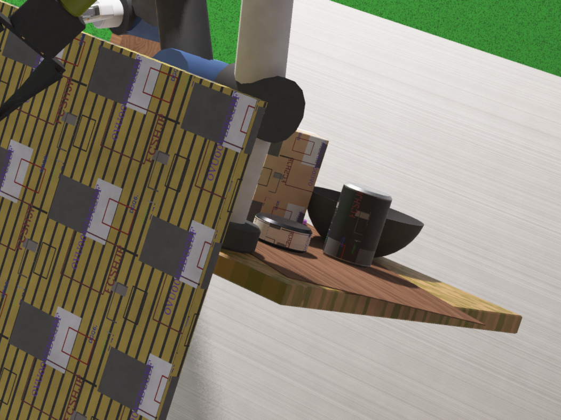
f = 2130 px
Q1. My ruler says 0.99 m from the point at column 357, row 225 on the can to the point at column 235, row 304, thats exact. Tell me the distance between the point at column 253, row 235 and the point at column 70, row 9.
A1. 0.54 m

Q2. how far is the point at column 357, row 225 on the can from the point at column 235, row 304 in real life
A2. 0.99 m

